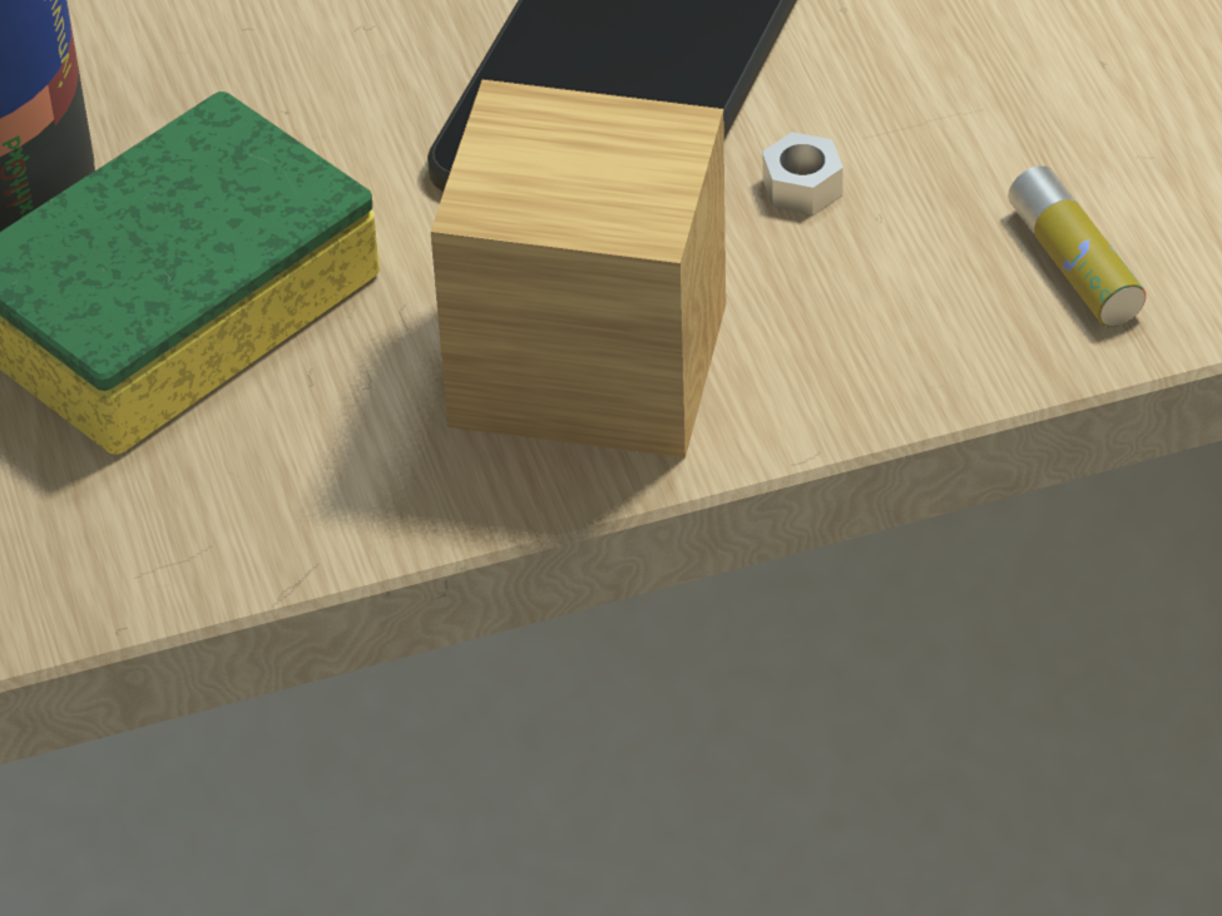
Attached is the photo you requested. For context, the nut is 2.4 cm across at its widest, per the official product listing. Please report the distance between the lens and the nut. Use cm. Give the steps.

Real size ≈ 2.4 cm (your figure)
Endpoints: (762, 172), (842, 172)
Apparent size = 842 - 762 = 80 px
Focal length ≈ 3990 px
Depth = focal length × real size / apparent size = 3990 × 2.4 / 80 = 119.7 cm
